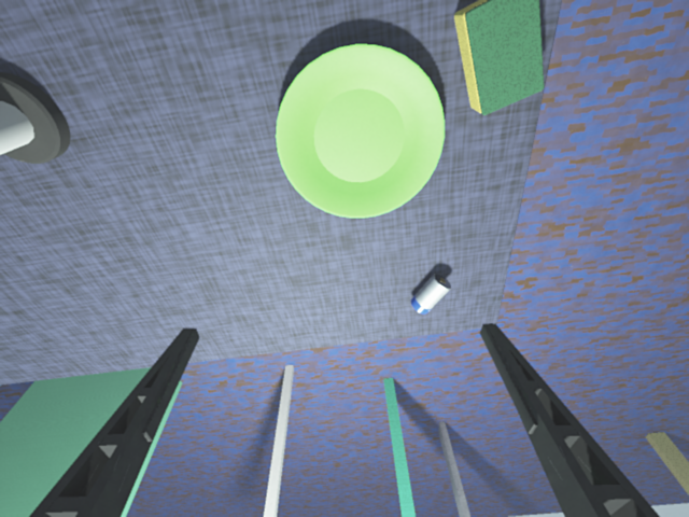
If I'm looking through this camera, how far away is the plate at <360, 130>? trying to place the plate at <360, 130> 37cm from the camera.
36.4cm.

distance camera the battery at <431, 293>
48.4cm.

